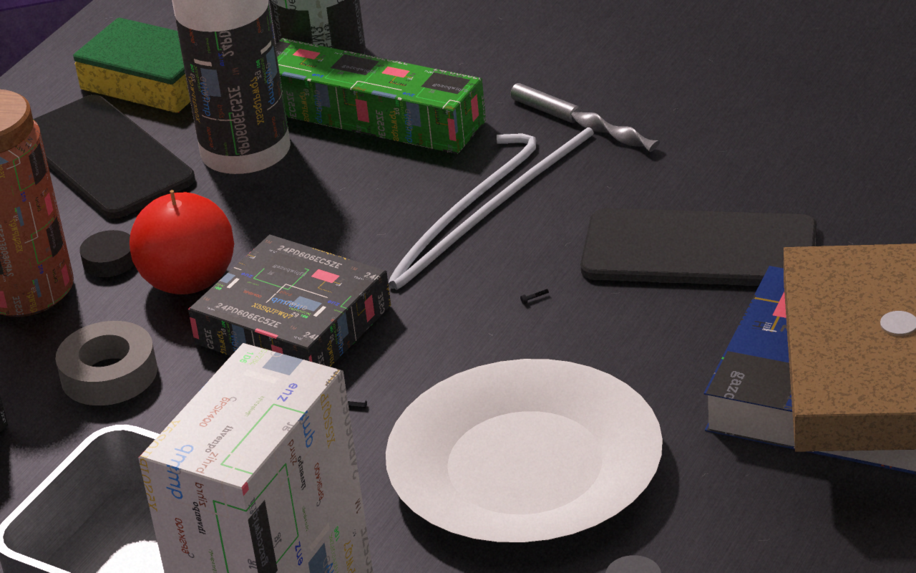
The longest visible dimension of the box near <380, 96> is 0.15 m.
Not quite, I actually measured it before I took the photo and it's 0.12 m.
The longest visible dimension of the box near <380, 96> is 0.12 m.
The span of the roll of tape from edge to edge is 0.05 m.
